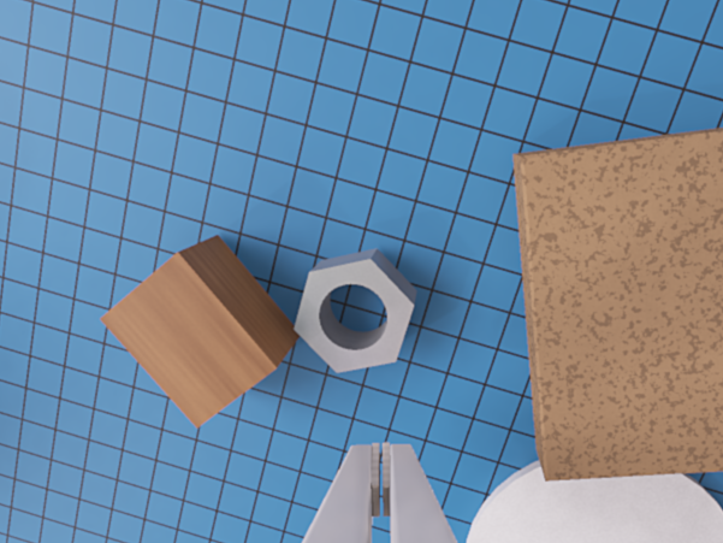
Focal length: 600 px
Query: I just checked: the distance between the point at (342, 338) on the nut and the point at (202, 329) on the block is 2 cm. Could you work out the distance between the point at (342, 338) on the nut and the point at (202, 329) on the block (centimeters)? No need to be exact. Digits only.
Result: 2
